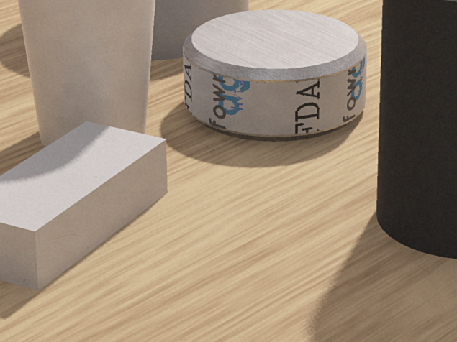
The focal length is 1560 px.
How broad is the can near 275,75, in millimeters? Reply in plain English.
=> For the can near 275,75, the width is 82 millimeters.
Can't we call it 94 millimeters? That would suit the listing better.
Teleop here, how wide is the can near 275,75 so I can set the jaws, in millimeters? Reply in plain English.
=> Measured across, the can near 275,75 comes to 82 millimeters.
